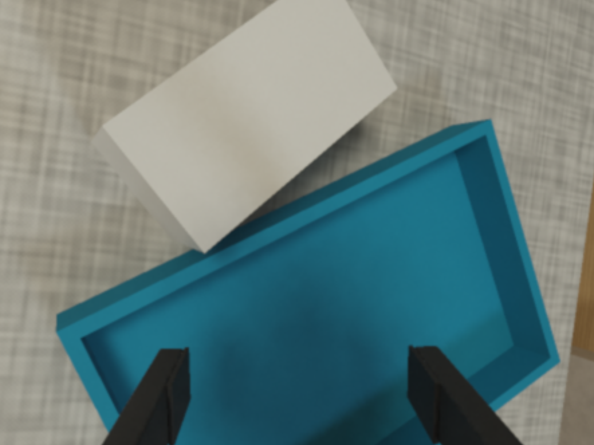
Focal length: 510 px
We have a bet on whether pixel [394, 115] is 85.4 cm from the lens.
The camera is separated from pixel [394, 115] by 25 cm.
